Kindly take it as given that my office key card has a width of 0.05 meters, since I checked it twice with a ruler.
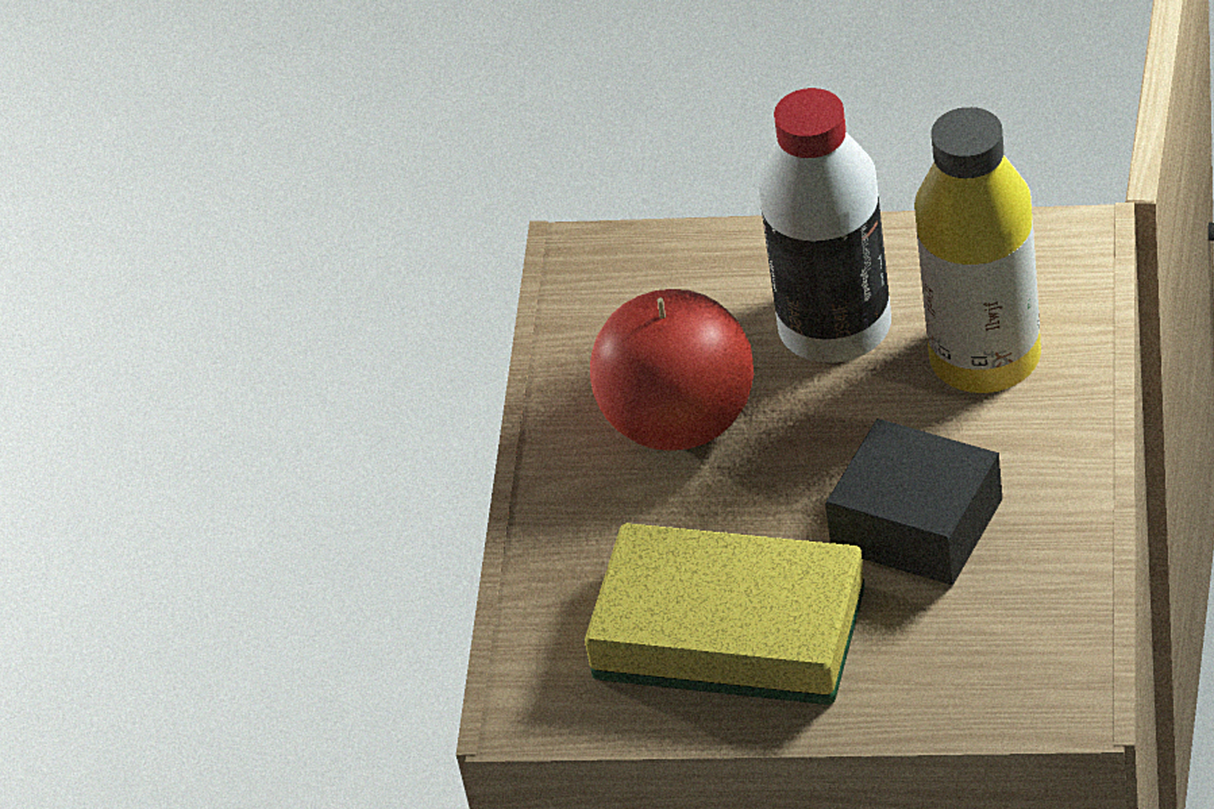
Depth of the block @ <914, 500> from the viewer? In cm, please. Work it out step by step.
Physical span ≈ 6.5 cm
Edge pixels: (840, 478), (987, 522)
Span in pixels = √((987 - 840)² + (522 - 478)²) = 153 px
Focal length ≈ 4010 px
Depth = focal length × physical span / span in pixels = 4010 × 6.5 / 153 = 170.4 cm
